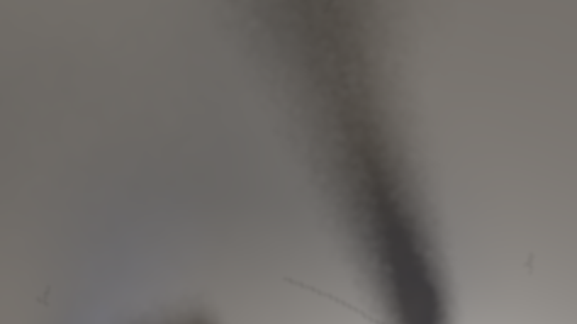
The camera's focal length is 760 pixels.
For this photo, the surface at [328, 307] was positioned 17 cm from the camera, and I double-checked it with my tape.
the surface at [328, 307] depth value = 17 cm
